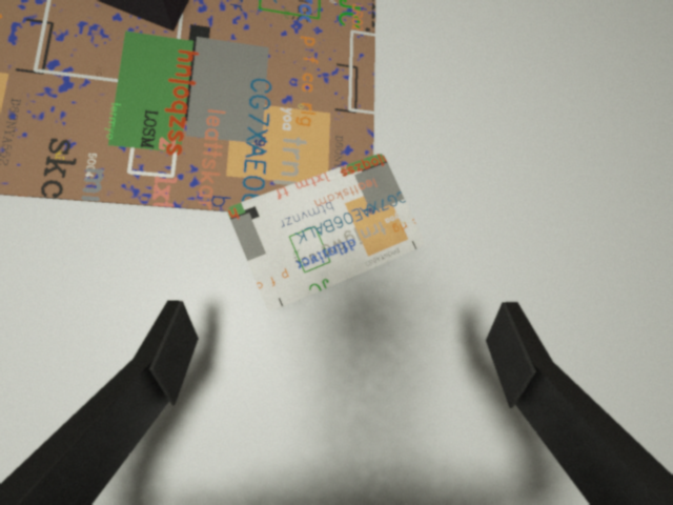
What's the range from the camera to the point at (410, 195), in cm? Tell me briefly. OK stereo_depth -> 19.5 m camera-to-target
19.5 m can't be right. It looks like about 19.5 cm.
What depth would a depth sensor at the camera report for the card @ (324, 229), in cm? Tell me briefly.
Looks like 18.1 cm.
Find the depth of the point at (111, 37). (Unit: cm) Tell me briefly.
The camera is 18 cm from the point at (111, 37).
